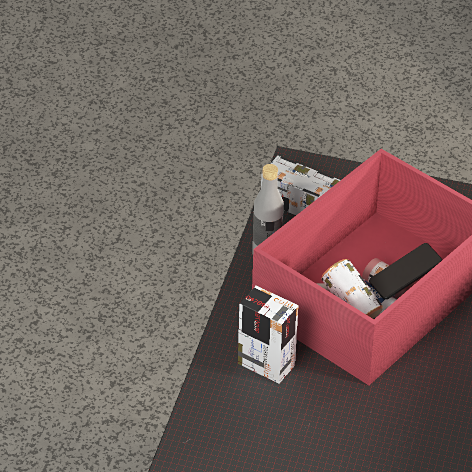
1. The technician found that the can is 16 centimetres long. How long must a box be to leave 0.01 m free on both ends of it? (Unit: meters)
0.18
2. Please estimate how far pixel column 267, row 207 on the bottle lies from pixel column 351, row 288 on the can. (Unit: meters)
0.34
